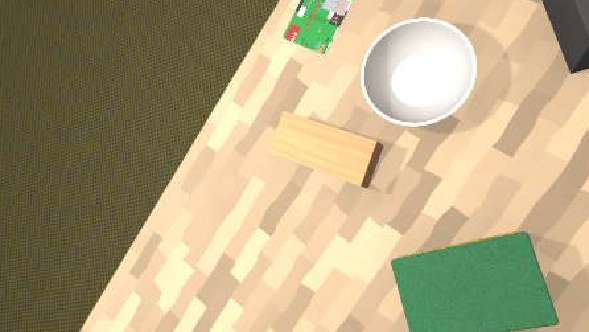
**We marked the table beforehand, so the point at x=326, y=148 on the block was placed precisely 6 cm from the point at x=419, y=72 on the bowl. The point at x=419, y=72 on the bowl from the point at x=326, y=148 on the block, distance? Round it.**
Between the point at x=419, y=72 on the bowl and the point at x=326, y=148 on the block, the distance is 6 cm.

